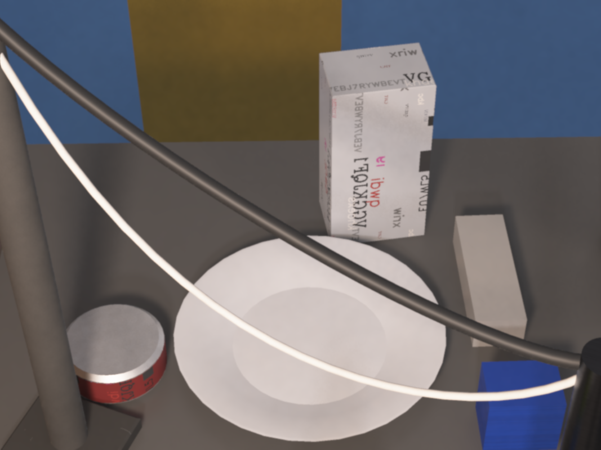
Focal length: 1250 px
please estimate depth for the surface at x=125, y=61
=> About 292.5 centimeters.
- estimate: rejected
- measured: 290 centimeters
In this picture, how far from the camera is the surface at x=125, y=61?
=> 290 centimeters.
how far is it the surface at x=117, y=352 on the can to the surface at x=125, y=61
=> About 197.6 centimeters.
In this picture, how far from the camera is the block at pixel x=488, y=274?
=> About 106.4 centimeters.
